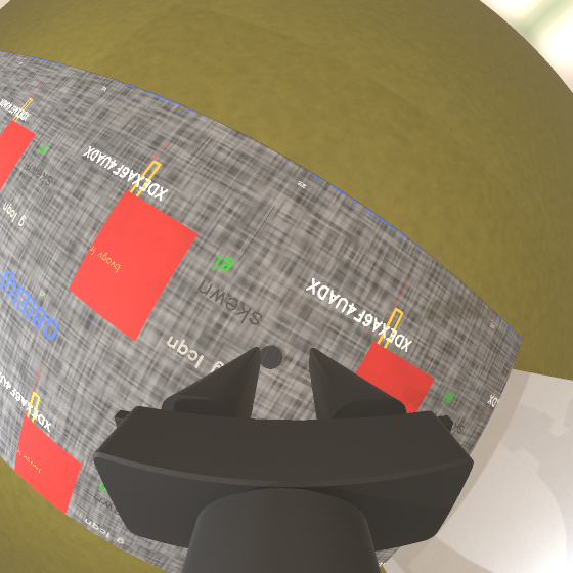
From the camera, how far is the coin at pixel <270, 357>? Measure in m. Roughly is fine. 0.25
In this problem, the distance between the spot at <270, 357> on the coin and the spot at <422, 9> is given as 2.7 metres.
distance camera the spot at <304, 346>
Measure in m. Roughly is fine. 0.25
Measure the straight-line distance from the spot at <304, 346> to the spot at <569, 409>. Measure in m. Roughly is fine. 0.5
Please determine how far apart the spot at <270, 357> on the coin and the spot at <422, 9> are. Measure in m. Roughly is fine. 2.7
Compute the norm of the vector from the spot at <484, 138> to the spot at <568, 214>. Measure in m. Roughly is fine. 1.02
